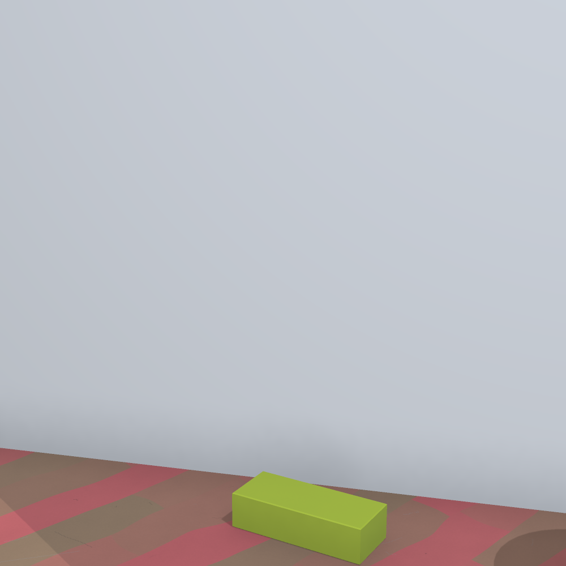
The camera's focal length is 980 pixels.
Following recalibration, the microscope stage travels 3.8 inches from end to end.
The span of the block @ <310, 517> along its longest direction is 2.9 inches.
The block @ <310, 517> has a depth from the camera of 17.3 inches.
